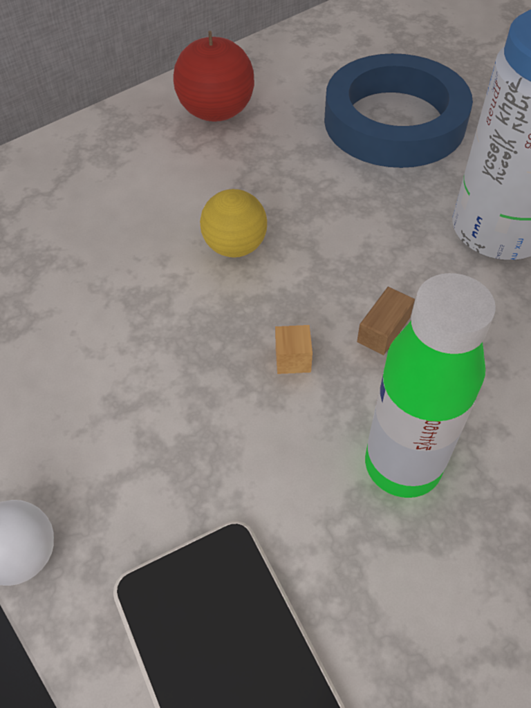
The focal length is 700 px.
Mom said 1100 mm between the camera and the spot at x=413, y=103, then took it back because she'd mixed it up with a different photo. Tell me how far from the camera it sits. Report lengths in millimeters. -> around 563 mm
